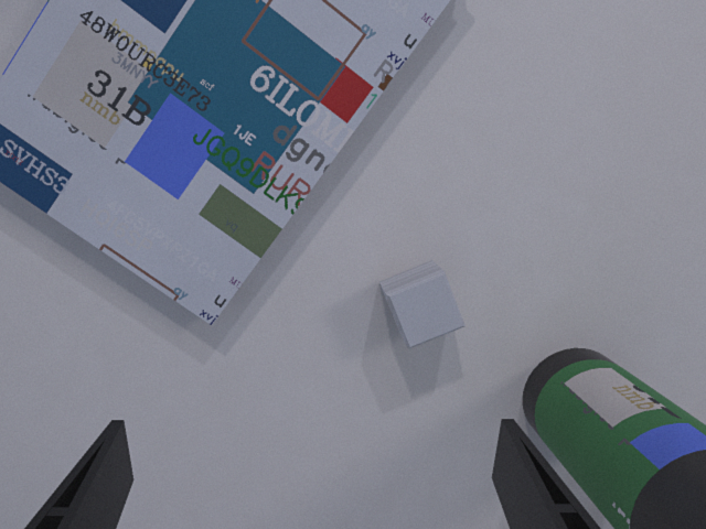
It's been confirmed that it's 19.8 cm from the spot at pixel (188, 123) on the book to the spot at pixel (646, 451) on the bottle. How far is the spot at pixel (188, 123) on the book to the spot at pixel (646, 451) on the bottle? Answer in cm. 19.8 cm
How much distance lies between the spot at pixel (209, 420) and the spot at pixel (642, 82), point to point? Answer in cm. Around 24 cm
